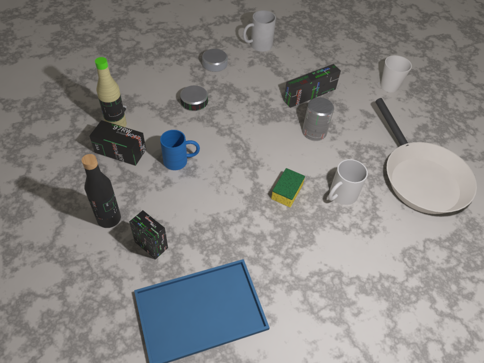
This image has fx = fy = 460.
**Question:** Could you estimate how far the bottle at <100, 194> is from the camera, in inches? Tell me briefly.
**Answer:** The camera is 40.5 in from the bottle at <100, 194>.

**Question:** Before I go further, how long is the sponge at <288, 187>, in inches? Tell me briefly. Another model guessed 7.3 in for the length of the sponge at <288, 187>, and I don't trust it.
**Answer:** 3.7 in end to end.

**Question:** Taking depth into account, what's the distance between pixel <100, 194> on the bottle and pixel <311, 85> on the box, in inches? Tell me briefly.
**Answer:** Somewhere around 28.7 in.

